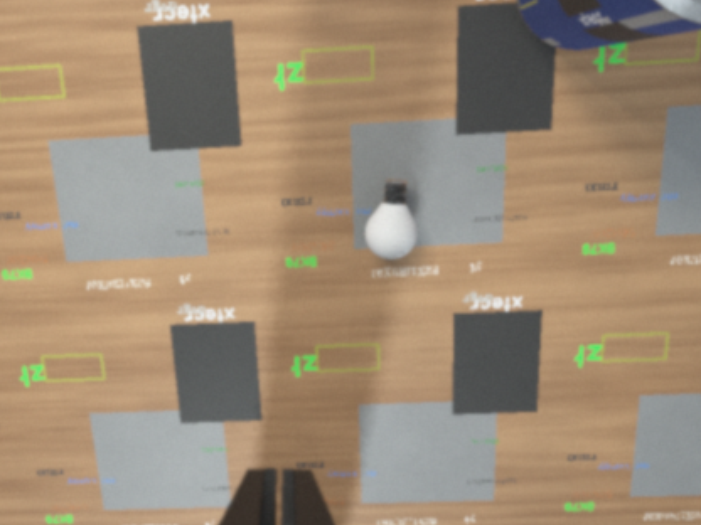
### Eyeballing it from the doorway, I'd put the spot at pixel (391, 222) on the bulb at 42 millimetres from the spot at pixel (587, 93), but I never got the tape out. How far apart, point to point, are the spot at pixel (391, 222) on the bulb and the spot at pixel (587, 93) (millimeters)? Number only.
119

